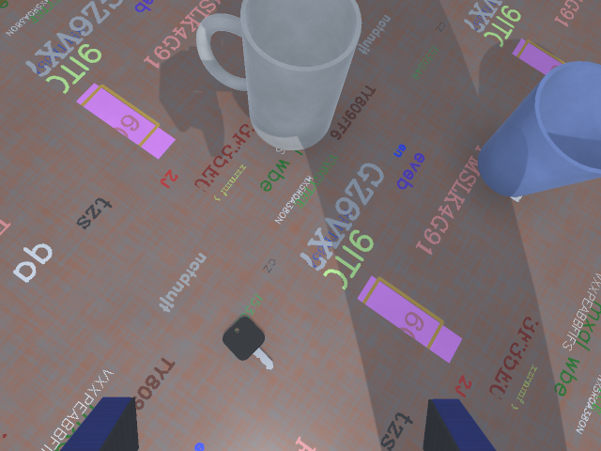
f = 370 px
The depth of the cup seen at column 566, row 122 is 301 millimetres.
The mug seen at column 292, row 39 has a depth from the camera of 289 millimetres.
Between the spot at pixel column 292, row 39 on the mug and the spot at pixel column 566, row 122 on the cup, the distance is 233 millimetres.
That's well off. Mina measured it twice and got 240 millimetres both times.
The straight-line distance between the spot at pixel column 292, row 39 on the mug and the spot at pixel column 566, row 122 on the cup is 240 millimetres.
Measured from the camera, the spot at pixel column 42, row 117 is 318 millimetres away.
